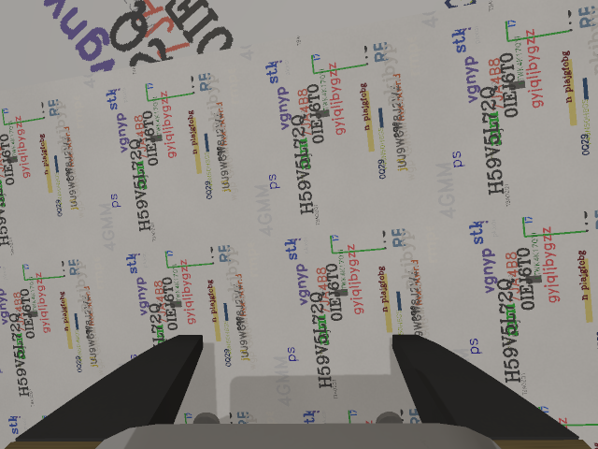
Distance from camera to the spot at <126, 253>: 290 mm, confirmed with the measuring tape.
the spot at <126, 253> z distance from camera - 290 mm
